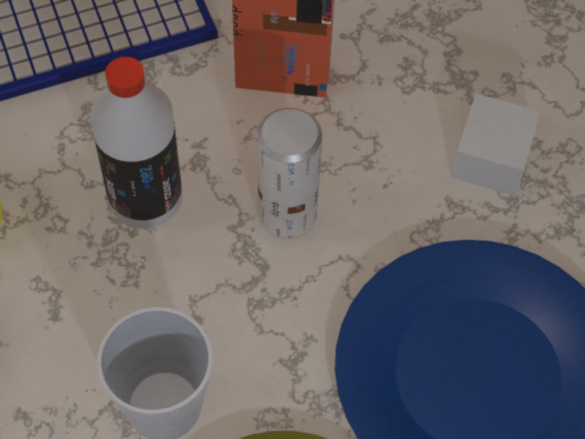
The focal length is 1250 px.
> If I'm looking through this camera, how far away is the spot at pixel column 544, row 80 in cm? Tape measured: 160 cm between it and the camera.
160 cm
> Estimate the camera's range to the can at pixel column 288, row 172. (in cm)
around 134.4 cm
